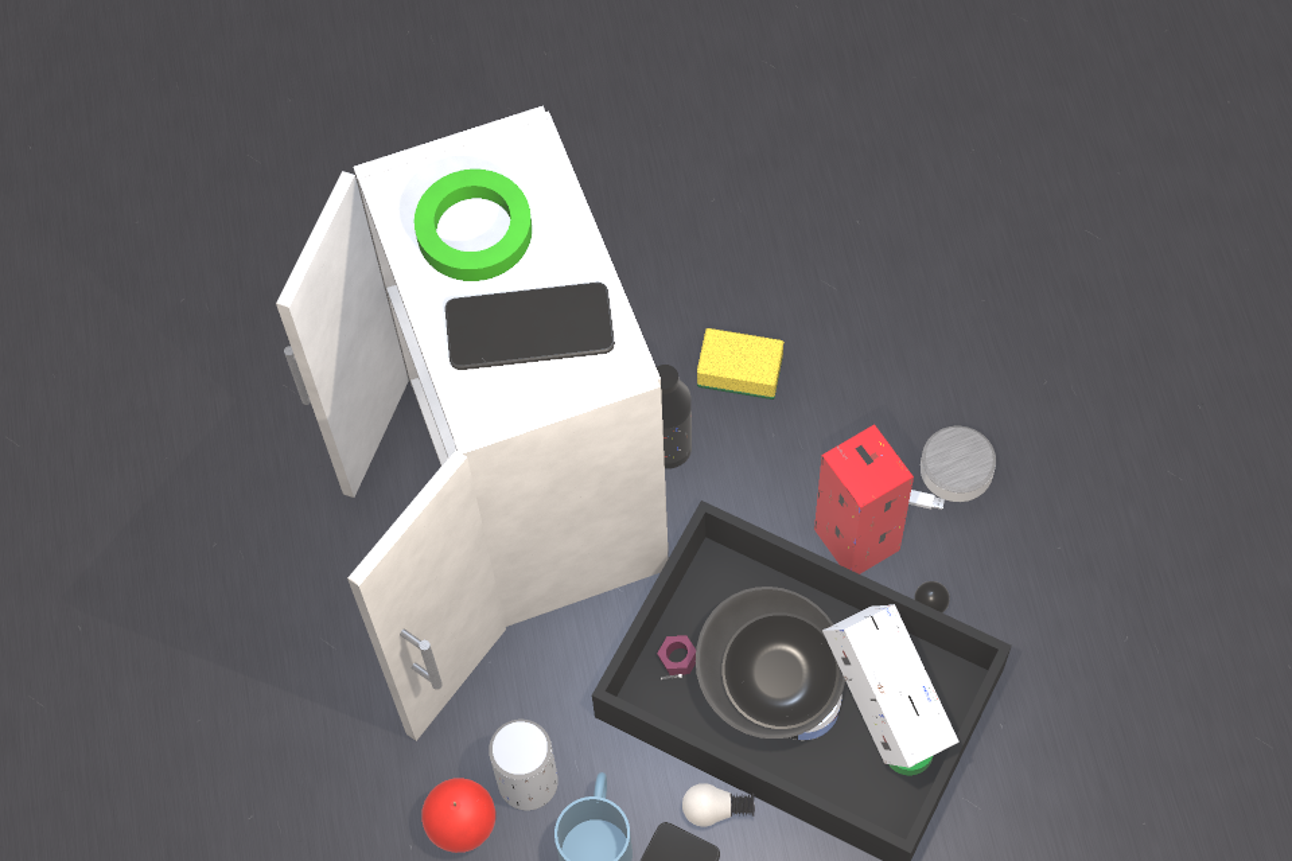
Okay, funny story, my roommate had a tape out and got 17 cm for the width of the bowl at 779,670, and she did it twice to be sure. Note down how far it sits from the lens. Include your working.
Real size ≈ 17.0 cm (from the question)
Edges: (729, 696), (830, 646)
Apparent size = sqrt((830 - 729)^2 + (696 - 646)^2) = 113 px
Focal length ≈ 2300 px
Depth = focal length * real size / apparent size = 2300 * 17.0 / 113 = 346.0 cm
